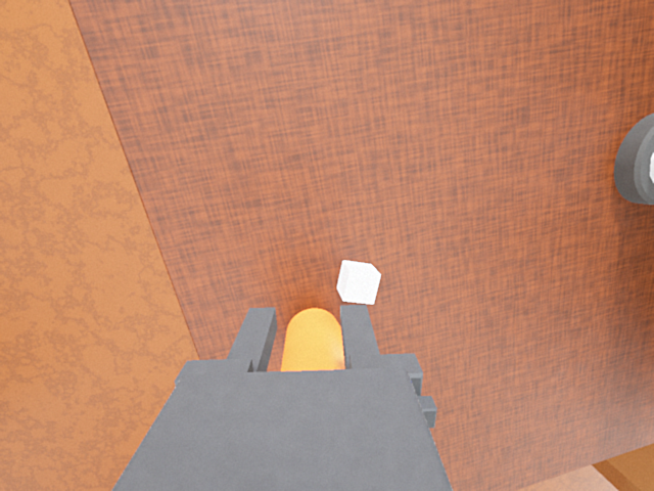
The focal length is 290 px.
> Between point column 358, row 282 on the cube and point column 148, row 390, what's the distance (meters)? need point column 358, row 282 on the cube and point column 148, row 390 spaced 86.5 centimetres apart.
1.102 m
